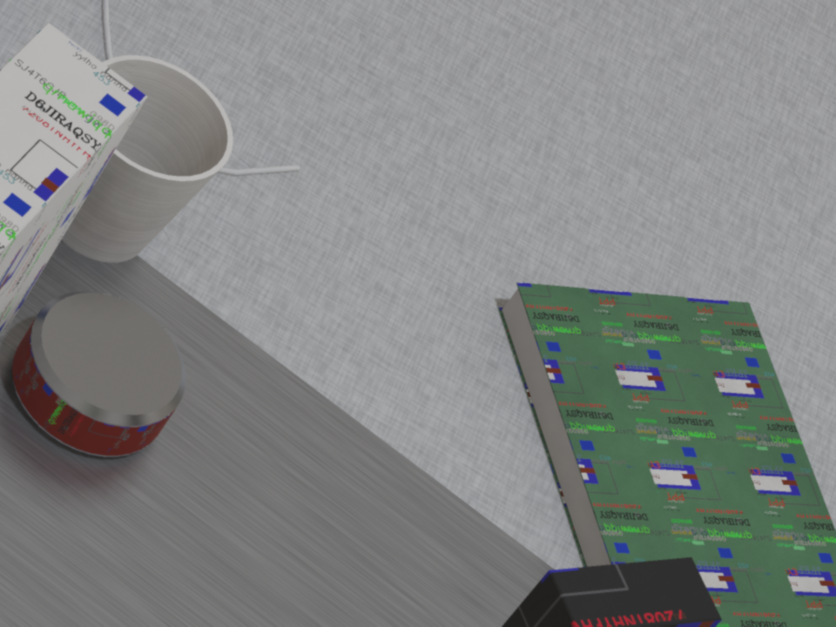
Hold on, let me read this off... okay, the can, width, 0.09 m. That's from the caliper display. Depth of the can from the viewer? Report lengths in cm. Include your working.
Actual size ≈ 9.0 cm (from the question)
Endpoints: (29, 328), (167, 419)
Apparent size = √((167 − 29)² + (419 − 328)²) = 165 px
Focal length ≈ 3680 px
Depth = focal length × actual size / apparent size = 3680 × 9.0 / 165 = 200.7 cm
